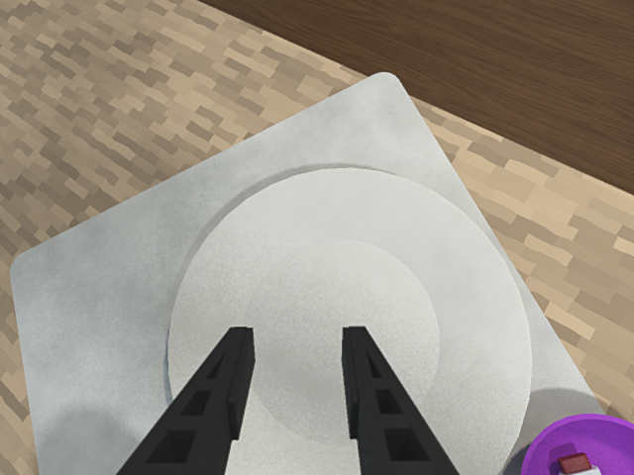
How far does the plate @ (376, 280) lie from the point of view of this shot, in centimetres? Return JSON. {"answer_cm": 28.6}
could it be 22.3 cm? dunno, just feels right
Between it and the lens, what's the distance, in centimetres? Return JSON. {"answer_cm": 28.6}
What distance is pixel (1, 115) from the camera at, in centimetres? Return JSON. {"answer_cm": 41.9}
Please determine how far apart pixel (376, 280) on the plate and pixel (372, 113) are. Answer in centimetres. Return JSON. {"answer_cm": 14.7}
